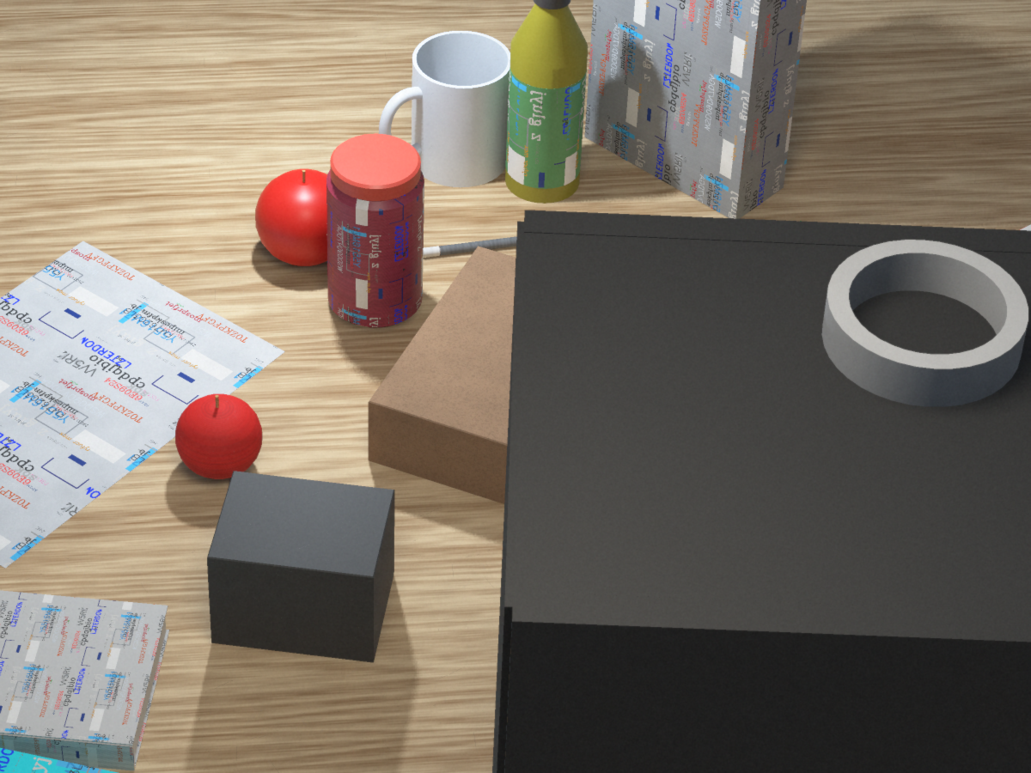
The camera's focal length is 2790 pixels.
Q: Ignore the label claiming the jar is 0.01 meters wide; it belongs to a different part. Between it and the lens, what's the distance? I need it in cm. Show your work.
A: Physical size ≈ 7.1 cm
Endpoints: (327, 231), (423, 231)
Size in pixels = 423 - 327 = 96 px
Distance = focal length * physical size / size in pixels = 2790 * 7.1 / 96 = 206.3 cm
